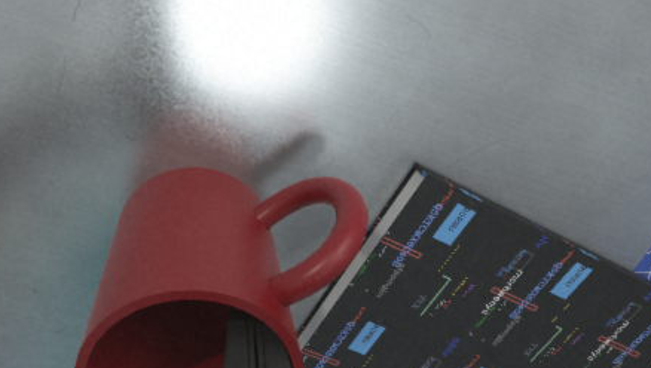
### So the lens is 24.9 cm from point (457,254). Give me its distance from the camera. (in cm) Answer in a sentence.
Along the camera's viewing axis, point (457,254) is 24.9 cm out.

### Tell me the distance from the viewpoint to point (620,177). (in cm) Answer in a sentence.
Point (620,177) is at a depth of 26.7 cm.

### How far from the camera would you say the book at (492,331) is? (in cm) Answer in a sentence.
Measured from the camera, the book at (492,331) is 27.2 cm away.

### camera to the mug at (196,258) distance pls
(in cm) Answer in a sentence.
Along the camera's viewing axis, the mug at (196,258) is 15.6 cm out.

